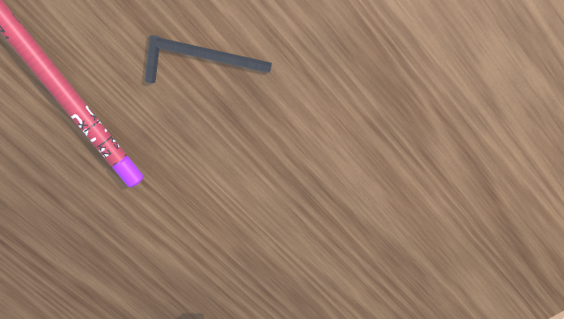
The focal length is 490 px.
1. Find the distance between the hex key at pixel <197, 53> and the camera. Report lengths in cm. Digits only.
18.8
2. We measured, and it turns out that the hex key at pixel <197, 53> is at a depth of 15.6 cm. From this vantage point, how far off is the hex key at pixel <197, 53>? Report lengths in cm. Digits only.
15.6
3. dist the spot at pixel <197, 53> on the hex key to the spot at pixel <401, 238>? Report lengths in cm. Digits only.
10
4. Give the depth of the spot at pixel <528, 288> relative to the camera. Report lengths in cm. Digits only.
19.4
